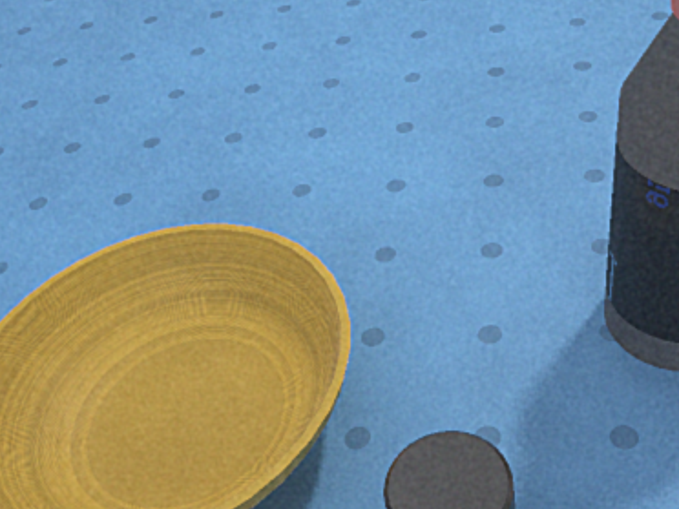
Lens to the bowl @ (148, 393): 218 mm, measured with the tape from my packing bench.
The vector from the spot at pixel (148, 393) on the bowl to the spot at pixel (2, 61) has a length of 239 mm.
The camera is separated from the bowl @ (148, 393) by 218 mm.
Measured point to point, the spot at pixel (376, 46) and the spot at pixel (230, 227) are 146 mm apart.
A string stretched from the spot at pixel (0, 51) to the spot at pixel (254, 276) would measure 243 mm.
